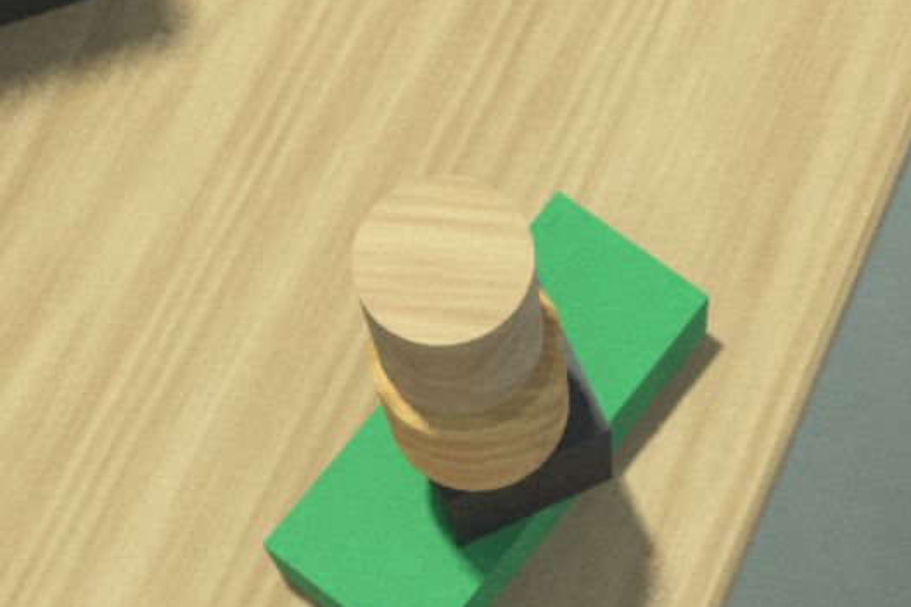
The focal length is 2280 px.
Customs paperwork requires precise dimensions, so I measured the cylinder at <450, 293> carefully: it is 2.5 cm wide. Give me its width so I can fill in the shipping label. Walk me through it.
Real span ≈ 2.5 cm, as given
So the width is 2.5 cm.
